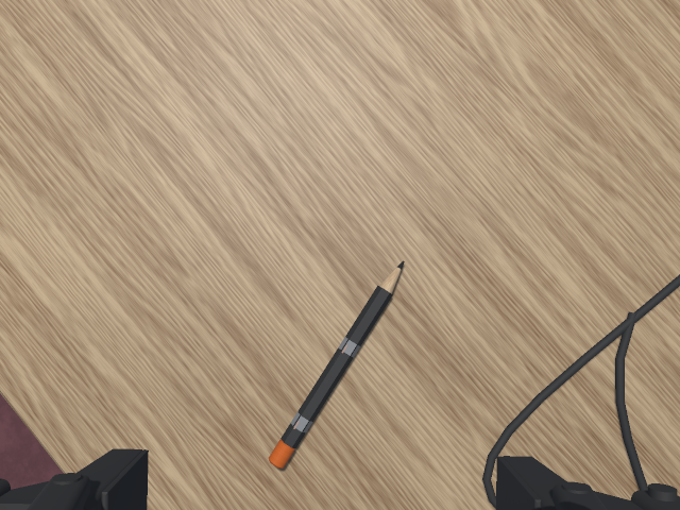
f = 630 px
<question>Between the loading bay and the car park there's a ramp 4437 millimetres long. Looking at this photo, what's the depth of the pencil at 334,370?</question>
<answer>355 millimetres</answer>
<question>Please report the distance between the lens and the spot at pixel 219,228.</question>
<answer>370 millimetres</answer>
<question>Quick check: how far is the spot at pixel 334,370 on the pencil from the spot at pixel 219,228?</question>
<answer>106 millimetres</answer>
